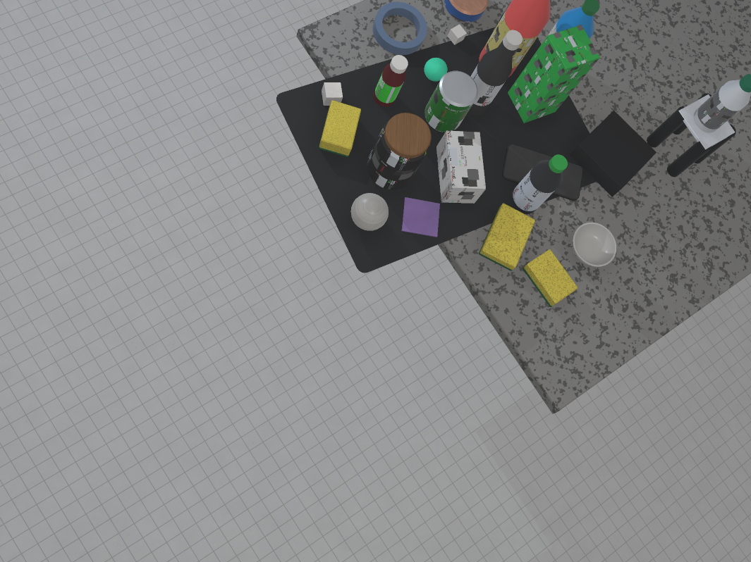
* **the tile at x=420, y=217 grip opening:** 7 centimeters
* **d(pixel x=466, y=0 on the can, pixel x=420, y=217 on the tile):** 47 centimeters
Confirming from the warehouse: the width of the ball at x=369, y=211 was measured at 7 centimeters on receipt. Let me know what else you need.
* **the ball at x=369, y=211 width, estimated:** 7 centimeters
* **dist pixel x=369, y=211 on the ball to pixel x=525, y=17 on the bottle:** 49 centimeters
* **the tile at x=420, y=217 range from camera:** 188 centimeters
